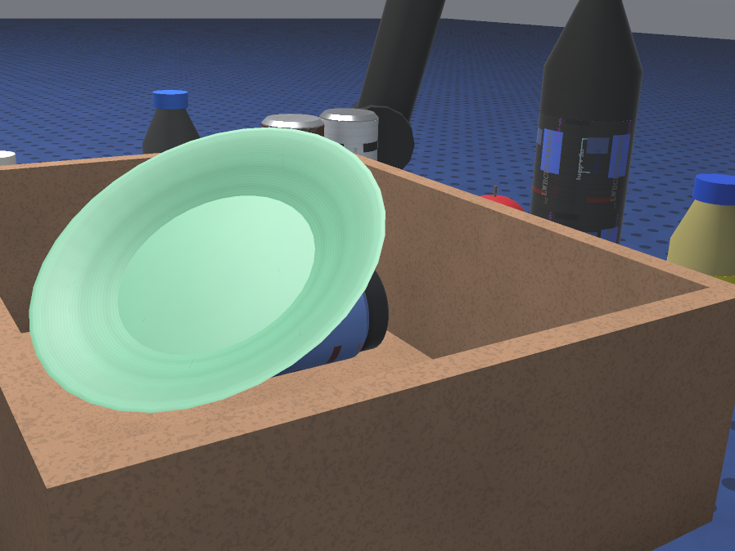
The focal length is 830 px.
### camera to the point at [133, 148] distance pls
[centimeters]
~123.3 centimetres

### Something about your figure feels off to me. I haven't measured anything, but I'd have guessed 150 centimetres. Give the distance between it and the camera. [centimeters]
~123.3 centimetres

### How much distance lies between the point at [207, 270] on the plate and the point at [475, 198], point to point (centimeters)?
~16.9 centimetres

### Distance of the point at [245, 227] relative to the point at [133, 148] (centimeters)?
~79.2 centimetres

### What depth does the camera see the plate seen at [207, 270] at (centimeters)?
~49.1 centimetres

